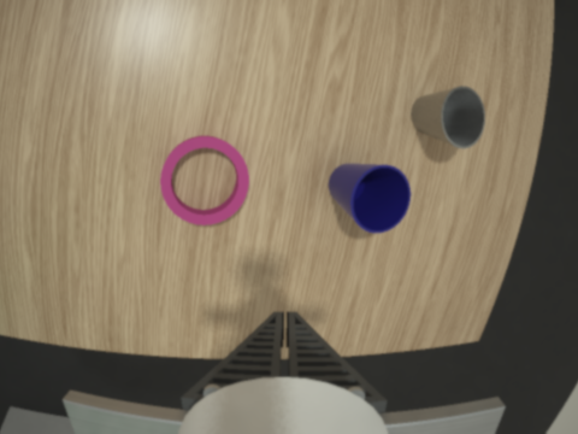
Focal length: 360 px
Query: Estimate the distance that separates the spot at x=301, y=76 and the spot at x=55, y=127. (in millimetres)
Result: 298
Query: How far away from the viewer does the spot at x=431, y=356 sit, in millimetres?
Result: 1855
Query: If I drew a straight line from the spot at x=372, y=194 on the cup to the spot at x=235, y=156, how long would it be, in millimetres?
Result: 181
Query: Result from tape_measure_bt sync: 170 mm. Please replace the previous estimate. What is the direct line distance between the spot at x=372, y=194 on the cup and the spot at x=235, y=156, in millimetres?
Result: 170
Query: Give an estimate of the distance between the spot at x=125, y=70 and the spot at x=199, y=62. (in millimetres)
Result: 80
